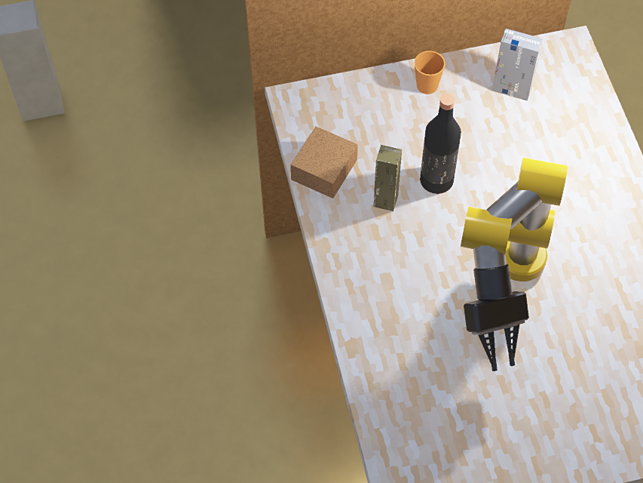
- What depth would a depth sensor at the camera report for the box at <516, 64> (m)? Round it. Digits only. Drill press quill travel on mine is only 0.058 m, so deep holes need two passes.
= 2.9
